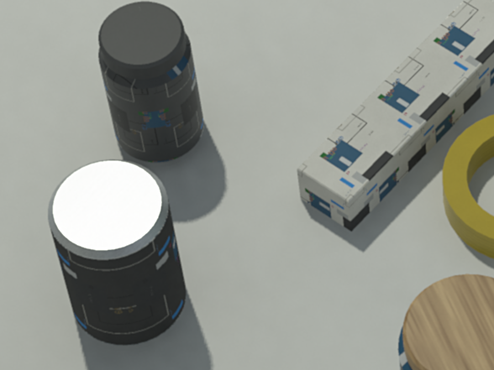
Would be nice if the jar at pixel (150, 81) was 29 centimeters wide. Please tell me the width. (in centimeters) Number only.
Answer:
6
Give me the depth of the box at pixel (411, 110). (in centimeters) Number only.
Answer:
168
